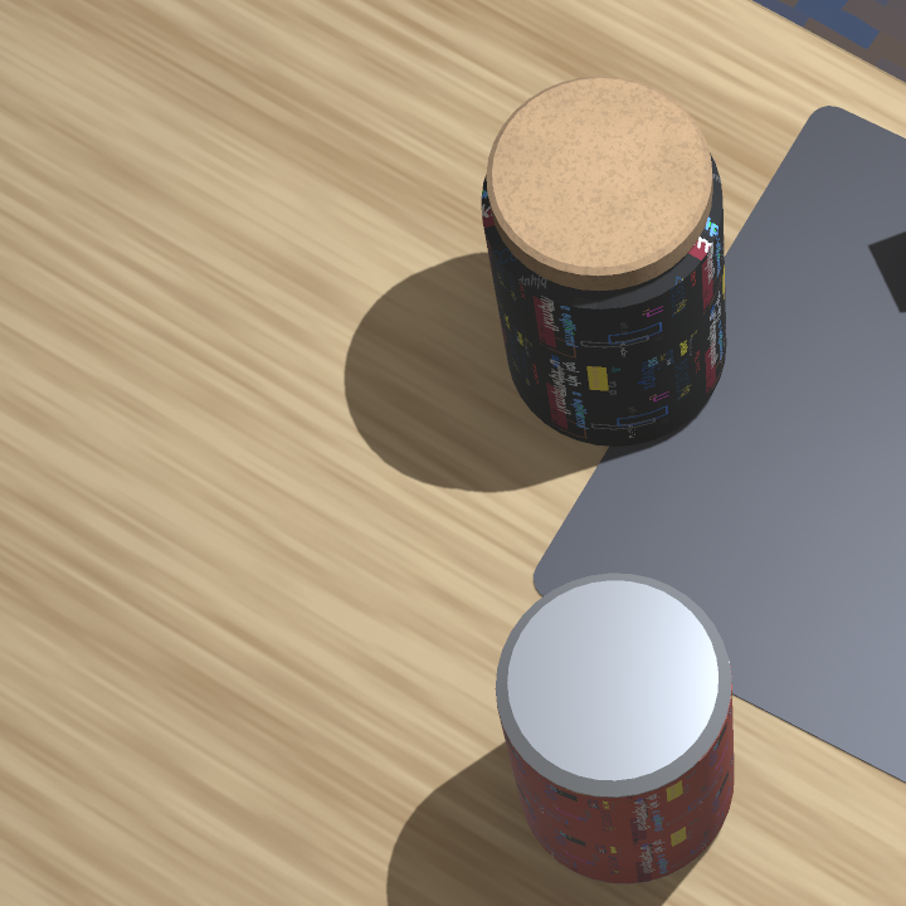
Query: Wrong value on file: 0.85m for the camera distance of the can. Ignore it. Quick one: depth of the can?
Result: 0.969m
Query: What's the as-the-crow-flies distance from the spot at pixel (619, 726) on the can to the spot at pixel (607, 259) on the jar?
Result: 0.15m
